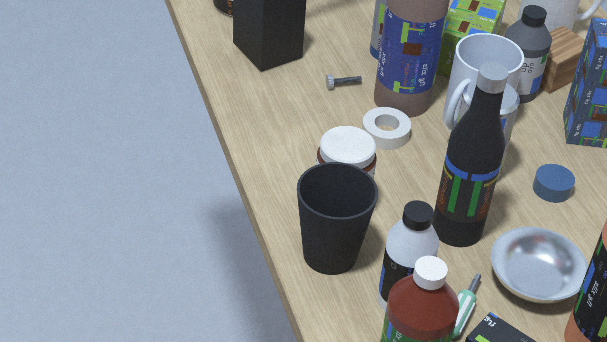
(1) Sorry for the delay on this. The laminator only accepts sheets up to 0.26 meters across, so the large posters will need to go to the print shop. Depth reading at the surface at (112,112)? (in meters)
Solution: 2.646 meters
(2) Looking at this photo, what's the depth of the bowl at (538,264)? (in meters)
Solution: 1.159 meters
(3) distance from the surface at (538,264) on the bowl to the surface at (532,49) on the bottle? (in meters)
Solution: 0.304 meters
